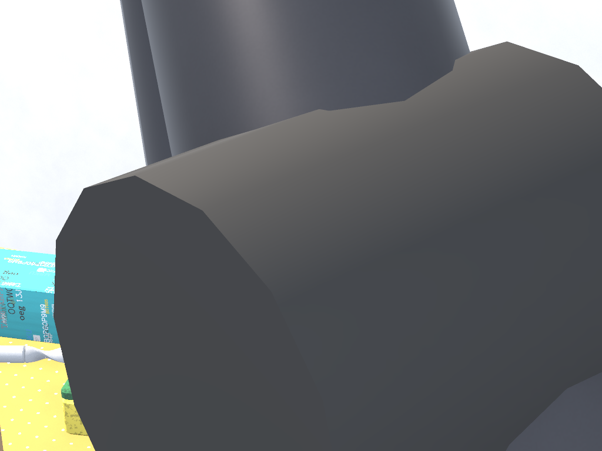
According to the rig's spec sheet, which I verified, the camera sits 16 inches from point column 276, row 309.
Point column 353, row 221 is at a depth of 17 inches.
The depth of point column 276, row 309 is 16 inches.
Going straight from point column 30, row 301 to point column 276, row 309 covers 35 inches.
